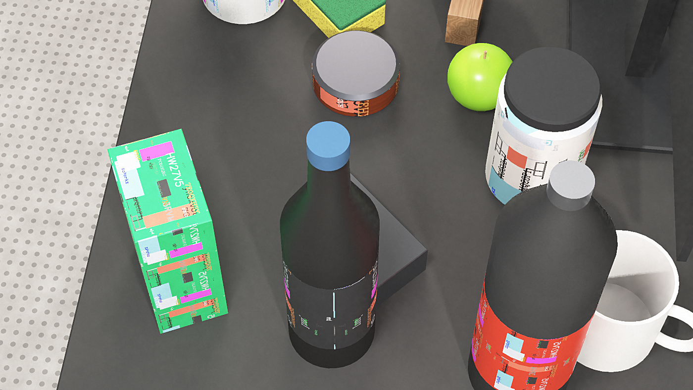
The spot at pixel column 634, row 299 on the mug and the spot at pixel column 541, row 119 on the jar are 19.7 centimetres apart.
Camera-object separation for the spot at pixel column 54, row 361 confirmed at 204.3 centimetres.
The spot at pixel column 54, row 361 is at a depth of 204.3 centimetres.
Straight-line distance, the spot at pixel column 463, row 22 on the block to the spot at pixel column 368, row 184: 19.4 centimetres.
